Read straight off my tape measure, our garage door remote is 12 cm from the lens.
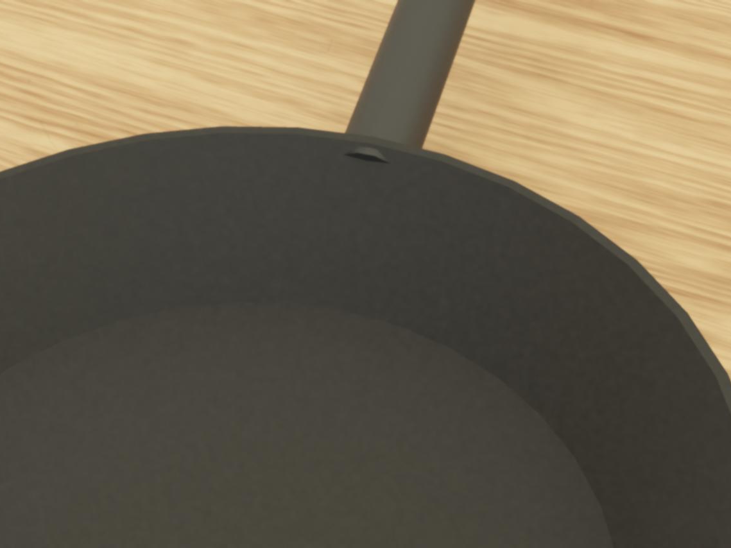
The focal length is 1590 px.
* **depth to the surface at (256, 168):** 43 cm
